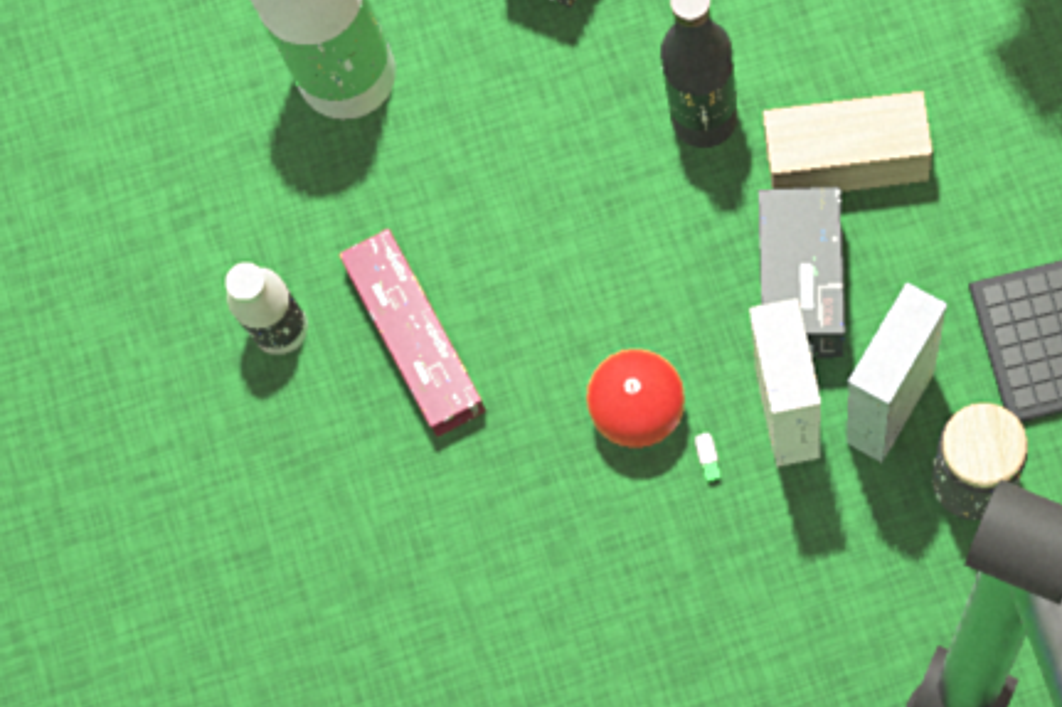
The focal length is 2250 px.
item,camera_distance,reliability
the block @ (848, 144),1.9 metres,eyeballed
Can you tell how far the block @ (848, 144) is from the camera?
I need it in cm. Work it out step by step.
Actual size ≈ 13.5 cm
Edge pixels: (770, 155), (926, 135)
Size in the image = √((926 − 770)² + (155 − 135)²) = 157 px
Distance = focal length × actual size ÷ size in the image = 2250 × 13.5 ÷ 157 = 193.5 cm
